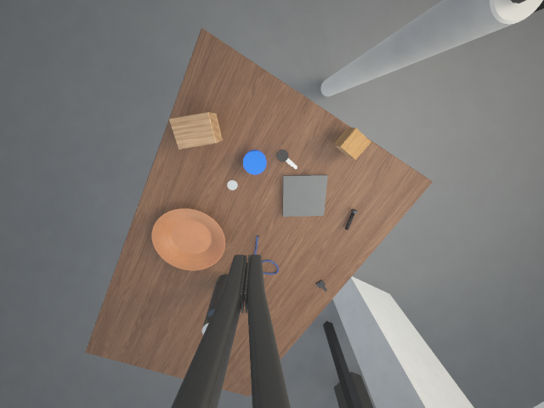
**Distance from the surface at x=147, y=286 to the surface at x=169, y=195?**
Just about 25 cm.

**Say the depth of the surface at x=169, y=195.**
Around 41.4 cm.

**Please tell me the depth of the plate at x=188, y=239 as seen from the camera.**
Looks like 44.9 cm.

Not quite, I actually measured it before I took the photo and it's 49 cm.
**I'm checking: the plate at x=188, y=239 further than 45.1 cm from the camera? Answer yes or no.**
yes

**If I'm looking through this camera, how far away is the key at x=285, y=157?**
It's 42.8 cm away.

